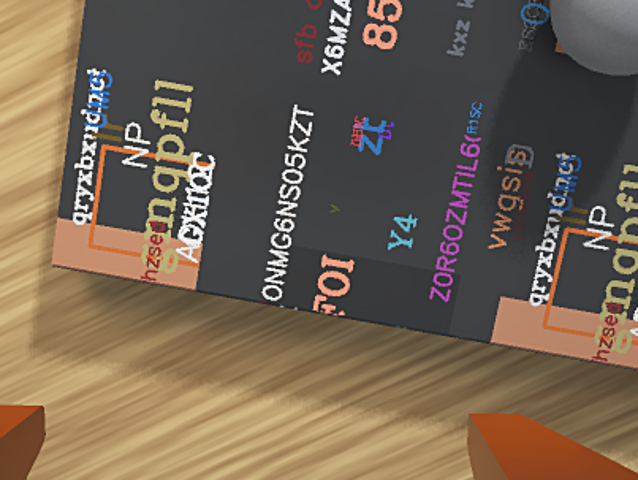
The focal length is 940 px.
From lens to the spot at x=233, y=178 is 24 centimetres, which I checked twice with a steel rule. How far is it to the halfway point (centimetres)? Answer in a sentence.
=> That comes to 12 centimetres.
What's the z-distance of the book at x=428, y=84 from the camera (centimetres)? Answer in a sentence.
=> The book at x=428, y=84 has a depth from the camera of 23 centimetres.
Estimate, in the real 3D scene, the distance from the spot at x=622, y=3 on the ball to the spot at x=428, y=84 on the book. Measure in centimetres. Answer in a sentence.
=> The distance from the spot at x=622, y=3 on the ball to the spot at x=428, y=84 on the book is 5 centimetres.
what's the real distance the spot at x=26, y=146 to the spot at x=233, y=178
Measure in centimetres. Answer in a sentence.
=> From the spot at x=26, y=146 to the spot at x=233, y=178 it is 6 centimetres.
